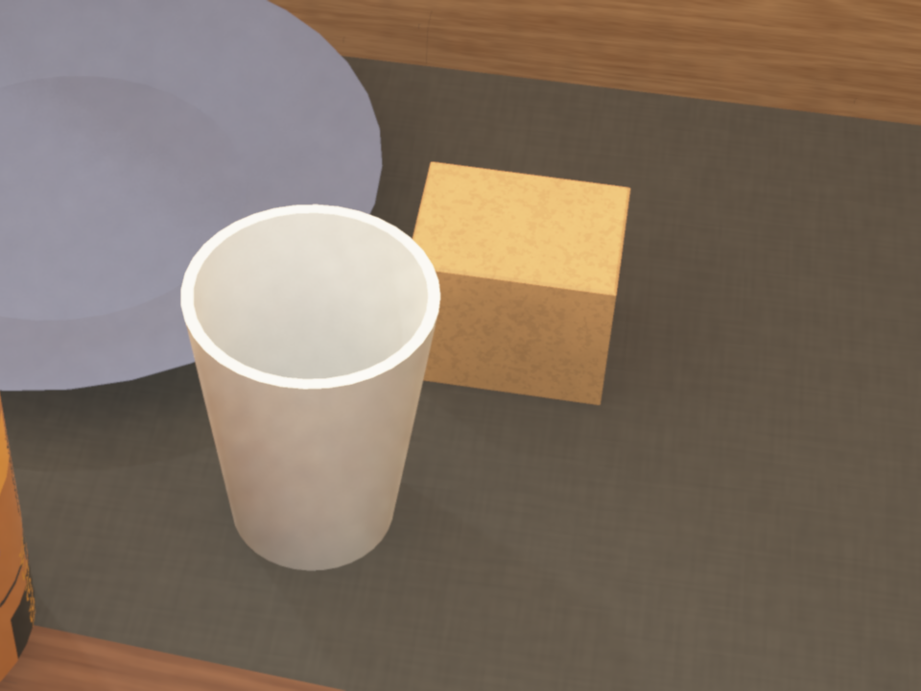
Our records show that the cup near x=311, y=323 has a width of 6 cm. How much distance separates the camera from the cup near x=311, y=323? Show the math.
Real size = 6.0 cm (given)
Edge pixels: (207, 411), (427, 358)
Size in the image = √((427 - 207)² + (411 - 358)²) = 226 px
Focal length ≈ 2020 px
Distance from the camera = focal length · real size / size in the image = 2020 · 6.0 / 226 = 53.6 cm
